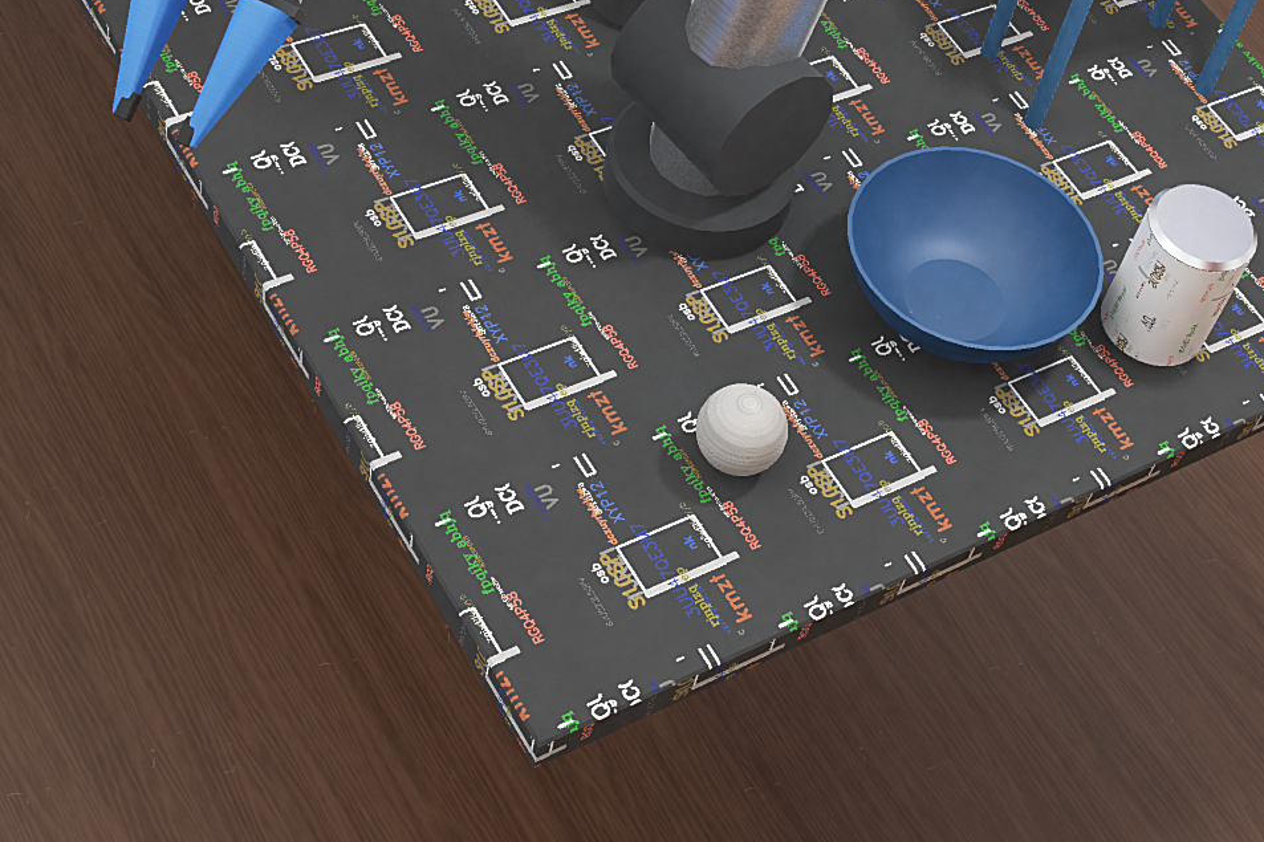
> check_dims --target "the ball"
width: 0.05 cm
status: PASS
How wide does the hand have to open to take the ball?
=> About 0.05 m, going by the photo. Is 0.05 cm a typo?
